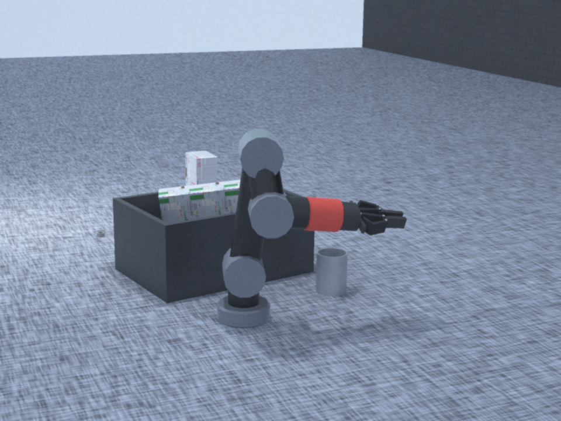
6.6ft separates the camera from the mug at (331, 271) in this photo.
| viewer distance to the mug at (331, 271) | 6.6ft |
